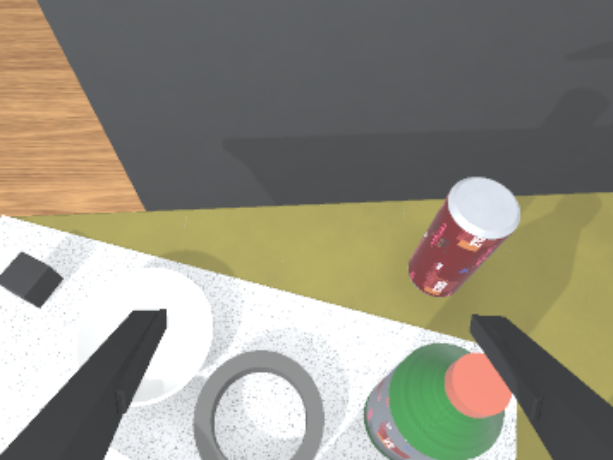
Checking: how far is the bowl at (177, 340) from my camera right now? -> That's 412mm.
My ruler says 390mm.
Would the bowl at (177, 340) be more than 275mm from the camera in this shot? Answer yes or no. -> yes
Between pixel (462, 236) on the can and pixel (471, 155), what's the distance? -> Straight line: 644mm.
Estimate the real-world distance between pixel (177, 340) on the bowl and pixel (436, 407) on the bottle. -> It comes to 228mm.
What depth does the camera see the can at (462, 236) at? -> That's 323mm.
